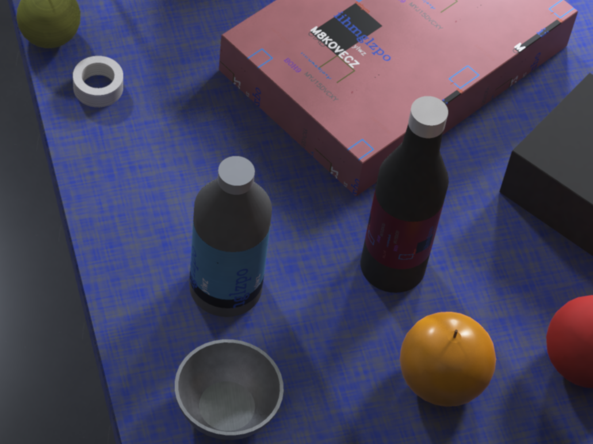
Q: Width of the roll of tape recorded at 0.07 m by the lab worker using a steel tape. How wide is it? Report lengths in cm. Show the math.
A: Actual span ≈ 7.0 cm (your figure)
No estimate is needed, so the answer is 7.0 cm.
